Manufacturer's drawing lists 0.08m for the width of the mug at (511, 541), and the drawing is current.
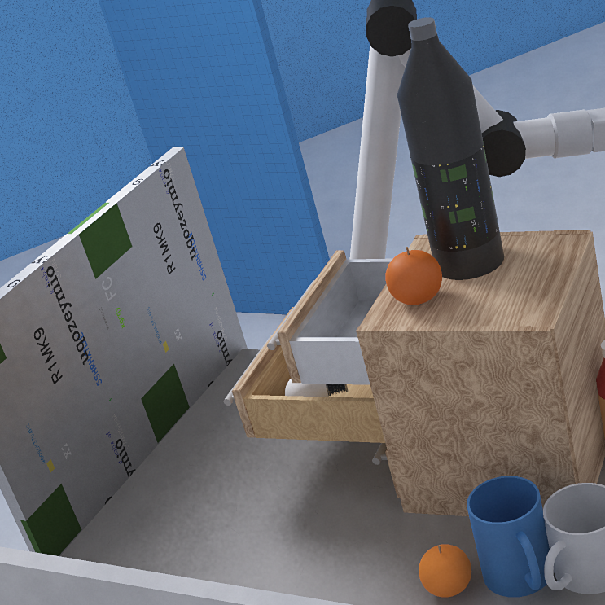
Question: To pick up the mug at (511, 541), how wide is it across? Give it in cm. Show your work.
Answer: True span ≈ 8.0 cm (from the question)
So the width is 8.0 cm.
